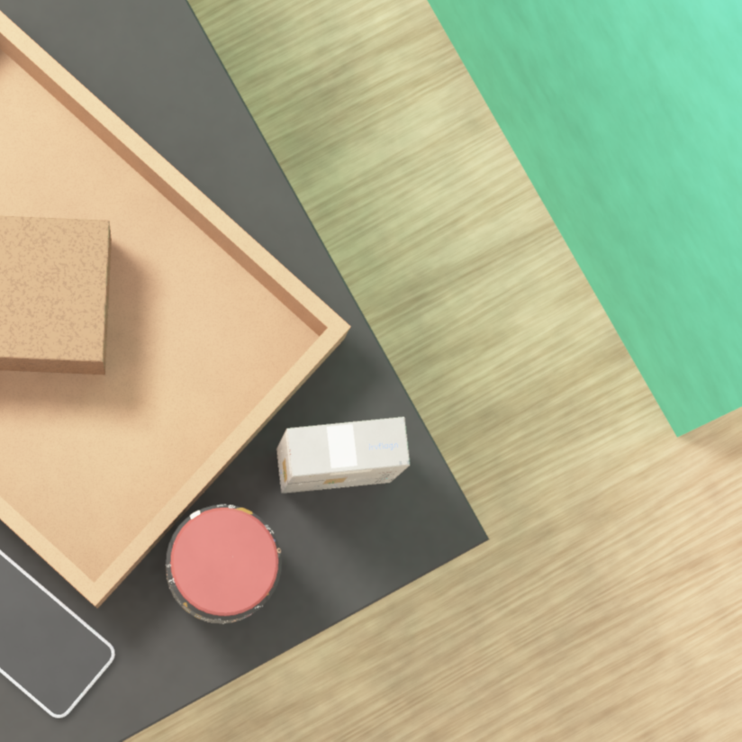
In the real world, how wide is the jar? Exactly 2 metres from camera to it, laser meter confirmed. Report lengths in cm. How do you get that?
Distance from the camera = 200.0 cm (given)
Edges: (166, 563), (281, 563)
Apparent size = 281 − 166 = 115 px
Focal length ≈ 2640 px
True size = distance from the camera × apparent size ÷ focal length = 200.0 × 115 ÷ 2640 = 8.7 cm
